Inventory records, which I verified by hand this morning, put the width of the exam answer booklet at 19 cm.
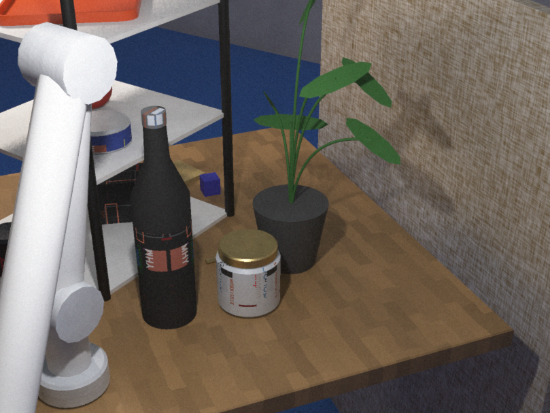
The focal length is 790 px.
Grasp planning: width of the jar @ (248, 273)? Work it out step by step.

Depth ≈ 106.7 cm
Edges: (216, 273), (279, 273)
Apparent span = 279 − 216 = 63 px
Actual span = depth × apparent span ÷ focal length = 106.7 × 63 ÷ 790 = 8.5 cm
